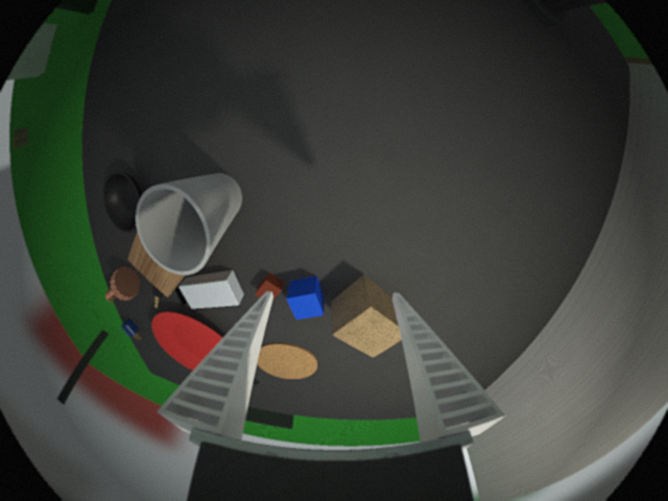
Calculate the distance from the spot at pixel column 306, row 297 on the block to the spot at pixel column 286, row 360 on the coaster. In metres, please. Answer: approximately 0.167m
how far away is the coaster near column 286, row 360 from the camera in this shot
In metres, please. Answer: approximately 0.331m
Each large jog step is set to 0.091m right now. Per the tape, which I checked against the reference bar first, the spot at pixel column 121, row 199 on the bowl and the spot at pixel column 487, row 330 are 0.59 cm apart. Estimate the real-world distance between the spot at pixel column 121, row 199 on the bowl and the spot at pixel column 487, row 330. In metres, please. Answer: About 0.588m, going by the photo. Is 0.59 cm a typo?
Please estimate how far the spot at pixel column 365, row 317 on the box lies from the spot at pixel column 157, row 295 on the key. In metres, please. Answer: approximately 0.306m
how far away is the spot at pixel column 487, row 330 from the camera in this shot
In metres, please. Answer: approximately 0.32m
